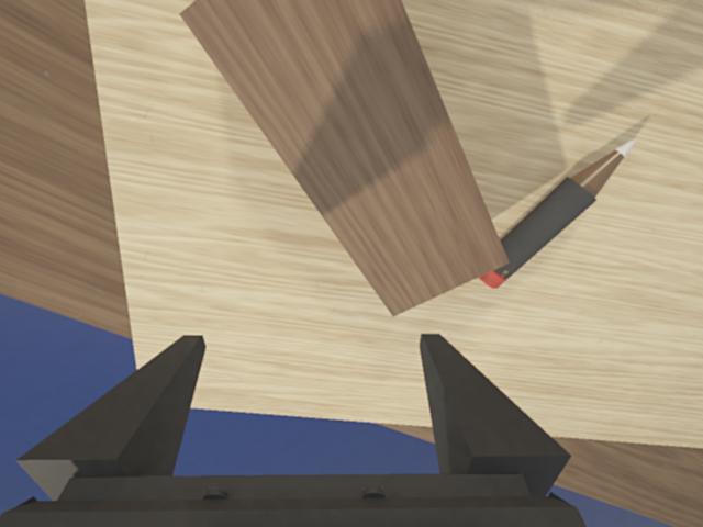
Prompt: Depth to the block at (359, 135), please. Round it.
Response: ~13 centimetres

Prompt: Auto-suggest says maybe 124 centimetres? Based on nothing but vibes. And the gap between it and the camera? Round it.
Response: ~13 centimetres

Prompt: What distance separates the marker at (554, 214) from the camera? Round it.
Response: ~17 centimetres

